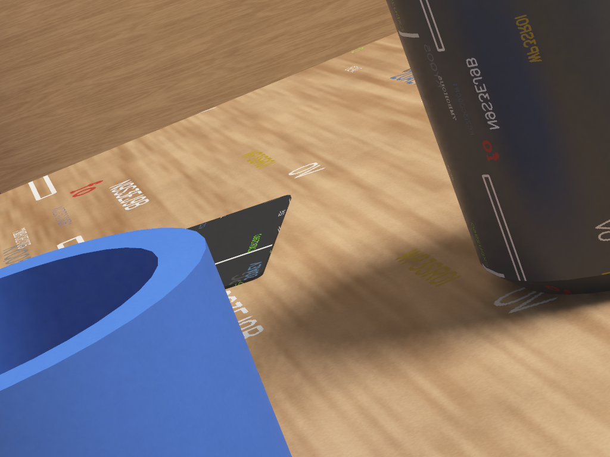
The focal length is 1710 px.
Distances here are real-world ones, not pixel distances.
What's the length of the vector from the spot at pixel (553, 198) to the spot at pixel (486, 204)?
Approximately 1.9cm.
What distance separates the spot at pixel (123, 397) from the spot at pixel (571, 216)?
roughly 11.3cm
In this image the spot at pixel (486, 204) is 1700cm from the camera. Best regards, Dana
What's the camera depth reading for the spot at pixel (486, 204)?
I think there's been a mix-up: it looks like 36.3cm, not 1700cm.
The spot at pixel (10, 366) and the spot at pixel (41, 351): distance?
I get 0.7cm.
